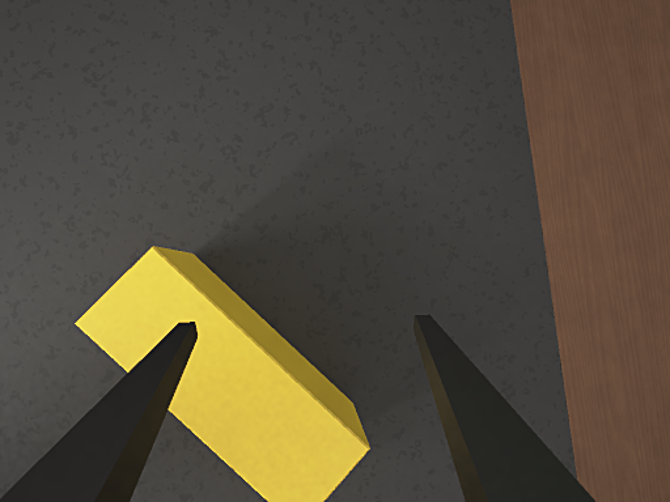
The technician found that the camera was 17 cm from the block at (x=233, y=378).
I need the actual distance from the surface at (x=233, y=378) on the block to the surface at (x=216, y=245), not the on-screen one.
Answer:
9.2 cm
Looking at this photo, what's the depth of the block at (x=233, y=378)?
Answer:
17 cm
